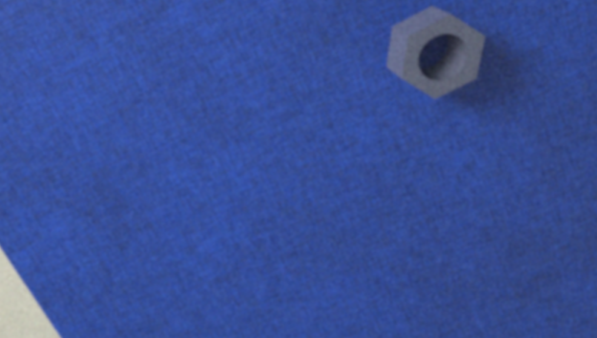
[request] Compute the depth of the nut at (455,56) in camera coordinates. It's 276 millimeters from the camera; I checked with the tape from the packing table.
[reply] 276 millimeters from the camera.
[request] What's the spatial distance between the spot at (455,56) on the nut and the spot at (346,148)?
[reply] Straight line: 65 millimeters.
